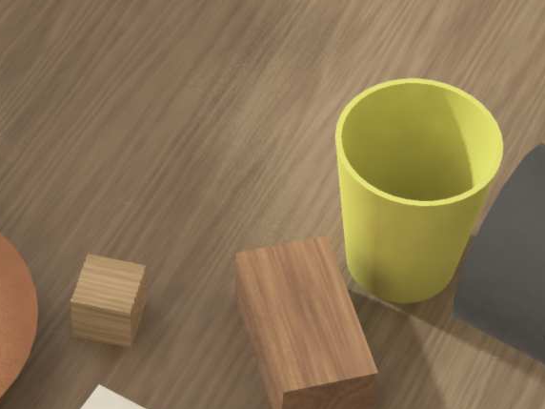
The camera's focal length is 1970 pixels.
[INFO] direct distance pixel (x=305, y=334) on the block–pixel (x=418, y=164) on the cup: 0.126 m.
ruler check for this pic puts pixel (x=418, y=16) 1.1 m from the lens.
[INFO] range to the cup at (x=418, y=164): 0.98 m.
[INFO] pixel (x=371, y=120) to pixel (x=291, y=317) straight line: 0.105 m.
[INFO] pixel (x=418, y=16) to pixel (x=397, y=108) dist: 0.158 m.
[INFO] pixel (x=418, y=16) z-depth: 1.1 m.
